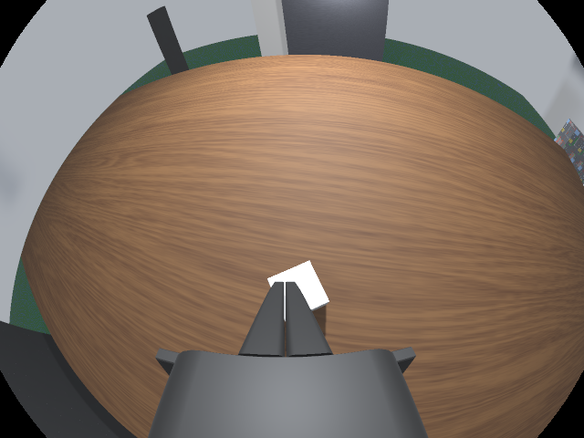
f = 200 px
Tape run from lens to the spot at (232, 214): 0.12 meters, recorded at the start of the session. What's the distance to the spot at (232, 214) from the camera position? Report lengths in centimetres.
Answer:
12 cm.
